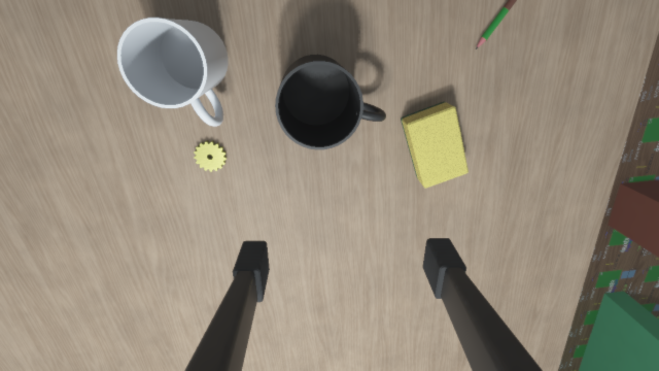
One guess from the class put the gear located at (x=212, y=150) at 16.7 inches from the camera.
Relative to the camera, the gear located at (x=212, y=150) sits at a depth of 18 inches.
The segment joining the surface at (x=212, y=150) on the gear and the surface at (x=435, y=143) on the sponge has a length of 11.6 inches.
